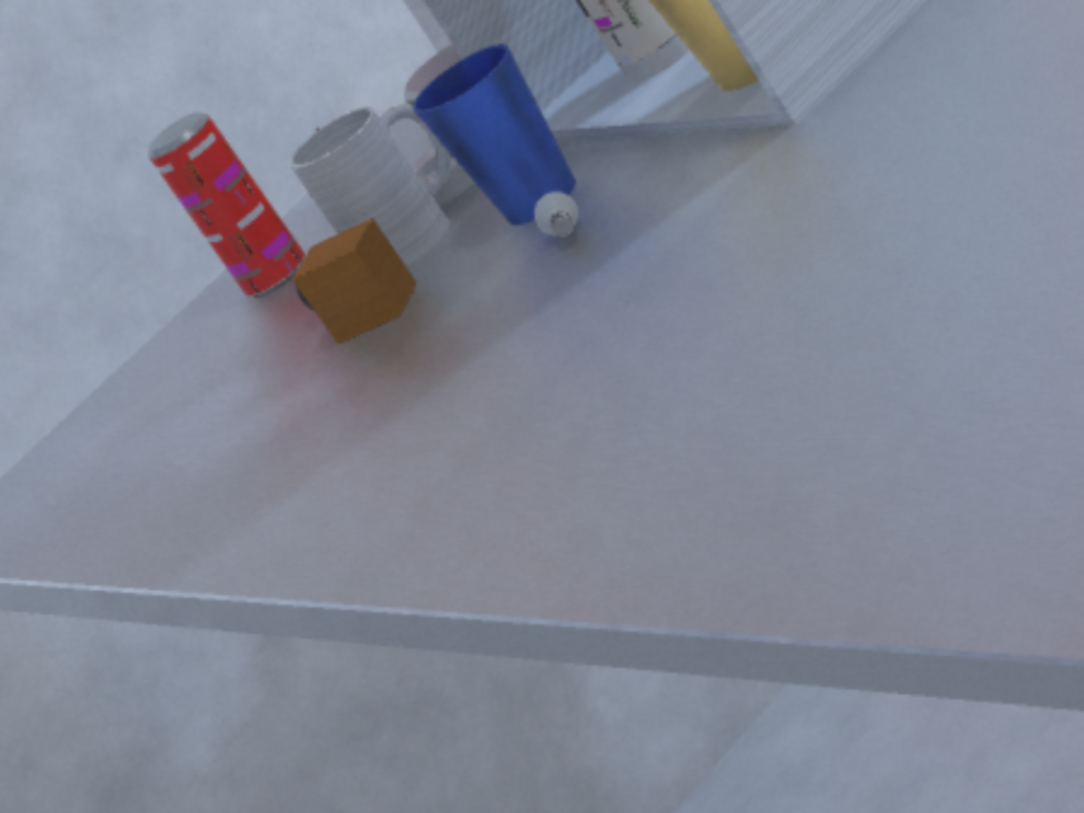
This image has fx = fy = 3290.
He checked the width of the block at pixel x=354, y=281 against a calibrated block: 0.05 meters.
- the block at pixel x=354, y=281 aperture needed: 0.05 meters
